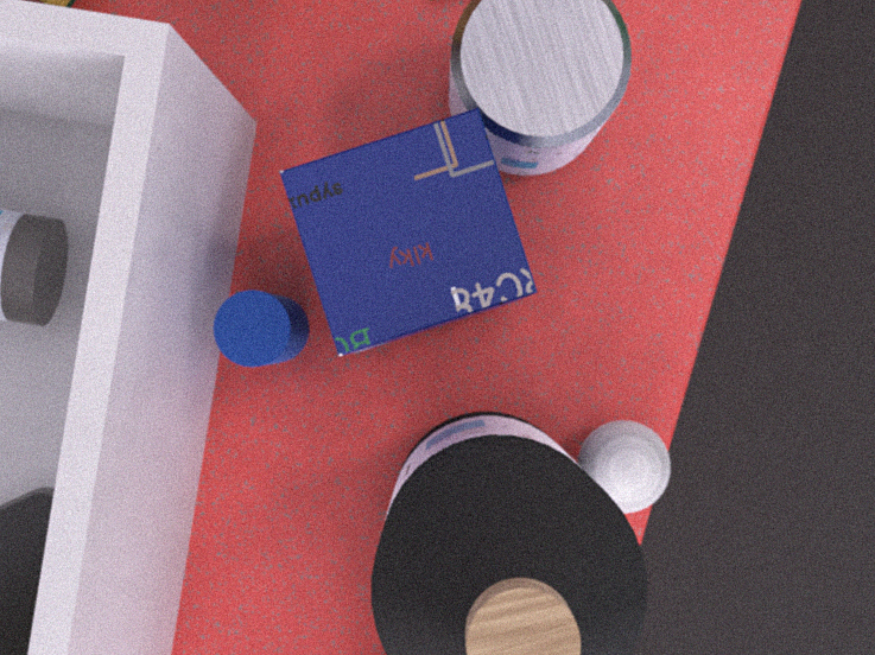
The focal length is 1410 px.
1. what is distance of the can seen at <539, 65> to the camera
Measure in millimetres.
about 572 millimetres
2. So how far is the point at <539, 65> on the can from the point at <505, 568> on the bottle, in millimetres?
about 248 millimetres
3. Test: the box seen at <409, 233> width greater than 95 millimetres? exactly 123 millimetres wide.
yep
